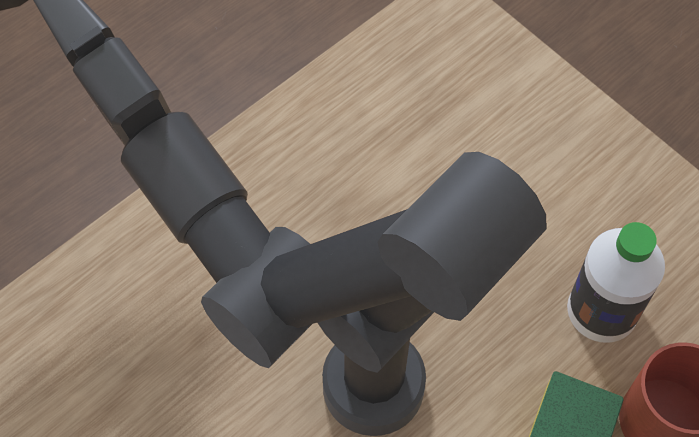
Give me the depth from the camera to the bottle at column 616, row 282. 95.6 centimeters
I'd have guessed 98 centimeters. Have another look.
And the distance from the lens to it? 95.6 centimeters
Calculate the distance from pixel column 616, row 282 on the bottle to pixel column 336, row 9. 125.5 centimeters
